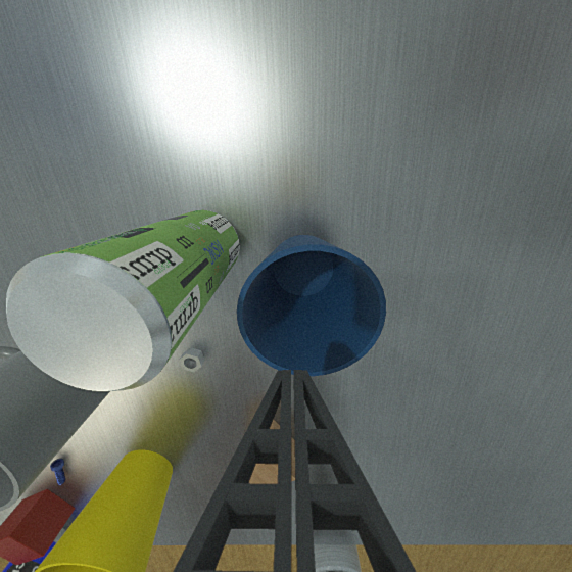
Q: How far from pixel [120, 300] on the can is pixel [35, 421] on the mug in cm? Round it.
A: about 16 centimeters
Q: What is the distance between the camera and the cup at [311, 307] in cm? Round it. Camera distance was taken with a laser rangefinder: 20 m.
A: It looks closer to 20 centimeters, so I'd double-check that 20 m.
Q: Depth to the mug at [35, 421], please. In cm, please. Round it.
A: about 16 centimeters
